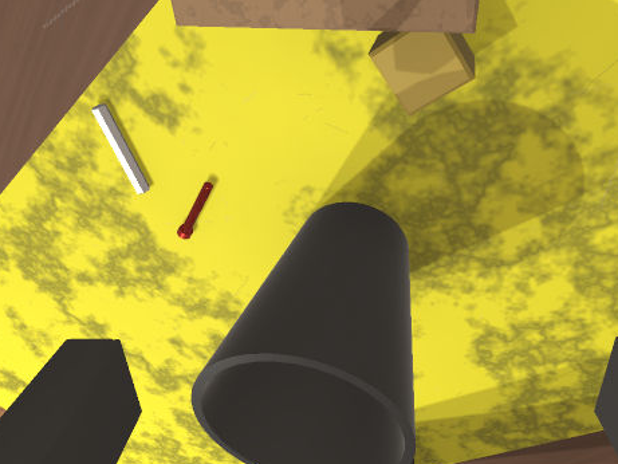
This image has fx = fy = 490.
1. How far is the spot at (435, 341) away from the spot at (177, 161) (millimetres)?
139 mm.
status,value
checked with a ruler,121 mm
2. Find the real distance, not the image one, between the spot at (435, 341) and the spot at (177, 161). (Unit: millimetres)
121 mm.
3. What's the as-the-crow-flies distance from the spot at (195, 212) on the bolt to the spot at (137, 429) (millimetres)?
188 mm.
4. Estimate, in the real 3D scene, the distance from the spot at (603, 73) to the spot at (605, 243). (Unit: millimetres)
56 mm.
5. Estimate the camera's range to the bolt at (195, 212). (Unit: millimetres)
182 mm.
